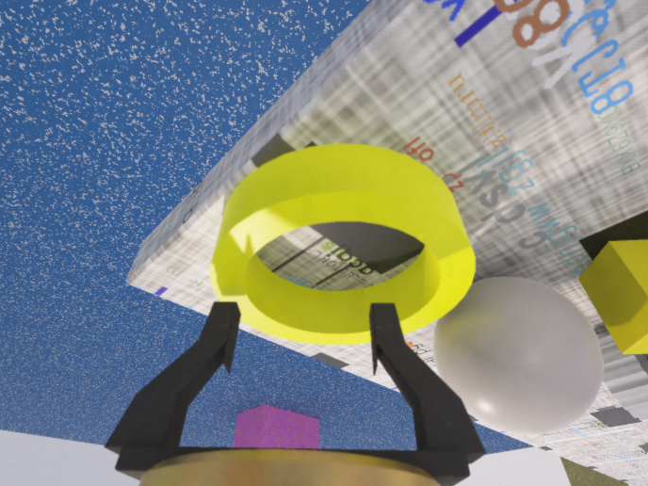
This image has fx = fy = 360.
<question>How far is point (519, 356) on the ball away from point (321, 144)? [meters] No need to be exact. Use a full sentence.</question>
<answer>The straight-line distance between point (519, 356) on the ball and point (321, 144) is 0.1 m.</answer>
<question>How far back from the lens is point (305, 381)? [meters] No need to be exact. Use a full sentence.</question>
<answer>The distance from the camera to point (305, 381) is 2.36 m.</answer>
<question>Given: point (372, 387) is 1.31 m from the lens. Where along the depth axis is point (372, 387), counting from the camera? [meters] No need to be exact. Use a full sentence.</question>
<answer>The distance between the lens and point (372, 387) is 1.31 m.</answer>
